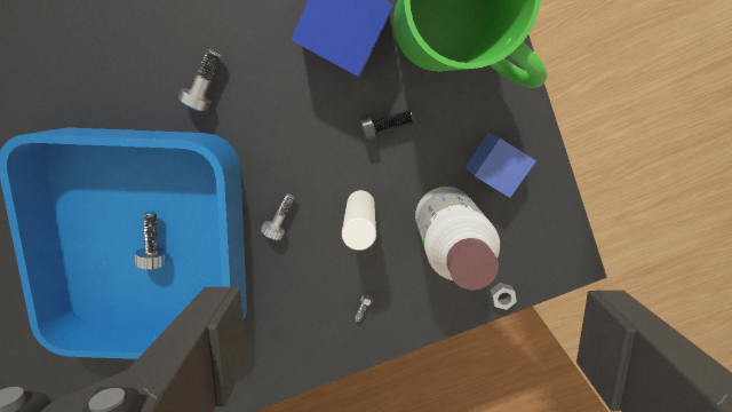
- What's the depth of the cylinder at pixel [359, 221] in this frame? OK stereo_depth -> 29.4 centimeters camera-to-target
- The stated value is 29.4 centimeters.
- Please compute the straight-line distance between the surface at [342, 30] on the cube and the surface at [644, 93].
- I get 124.4 centimeters.
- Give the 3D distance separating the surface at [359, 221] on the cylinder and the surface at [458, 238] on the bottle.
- I get 6.6 centimeters.
